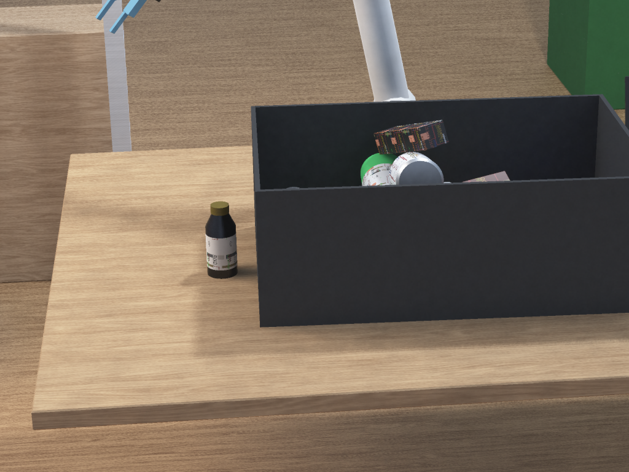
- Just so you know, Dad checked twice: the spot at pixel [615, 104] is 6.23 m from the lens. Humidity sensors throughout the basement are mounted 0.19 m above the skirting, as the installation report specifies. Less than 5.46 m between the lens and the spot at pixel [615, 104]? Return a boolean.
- False
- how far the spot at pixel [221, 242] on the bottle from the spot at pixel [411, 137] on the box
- 0.41 m
